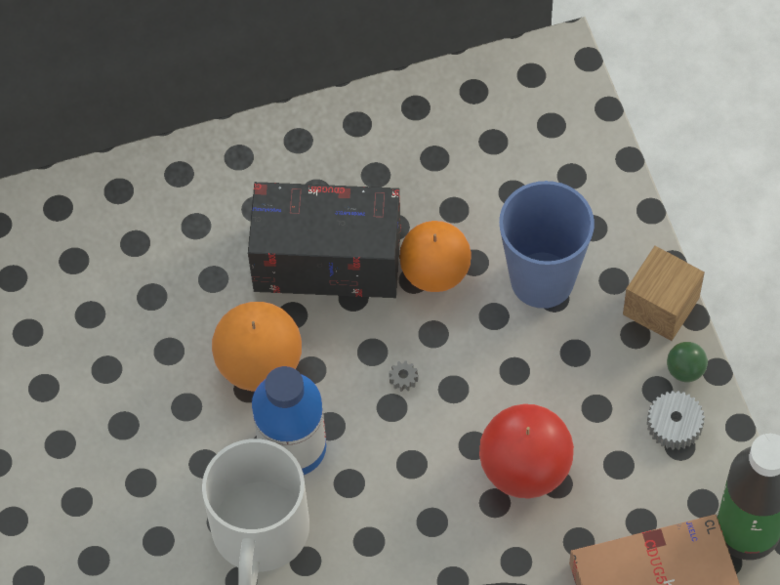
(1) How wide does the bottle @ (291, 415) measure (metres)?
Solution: 0.05 m
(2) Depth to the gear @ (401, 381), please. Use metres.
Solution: 2.09 m
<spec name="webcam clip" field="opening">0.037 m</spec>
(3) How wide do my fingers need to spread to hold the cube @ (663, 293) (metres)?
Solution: 0.05 m
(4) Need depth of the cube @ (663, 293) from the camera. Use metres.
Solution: 2.09 m
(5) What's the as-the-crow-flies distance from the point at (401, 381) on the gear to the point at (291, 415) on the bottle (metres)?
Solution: 0.14 m
